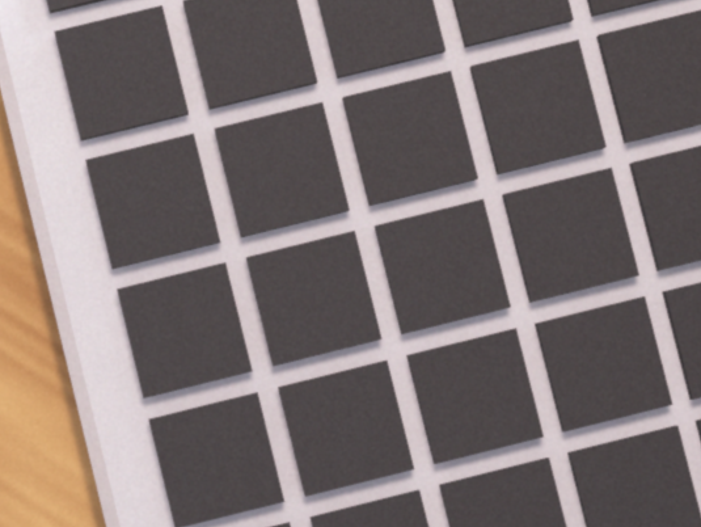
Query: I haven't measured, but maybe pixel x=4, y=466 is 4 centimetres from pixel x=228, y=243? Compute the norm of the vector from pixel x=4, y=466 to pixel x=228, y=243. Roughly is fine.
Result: 5 centimetres
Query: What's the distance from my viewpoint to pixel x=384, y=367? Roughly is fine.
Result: 41 centimetres
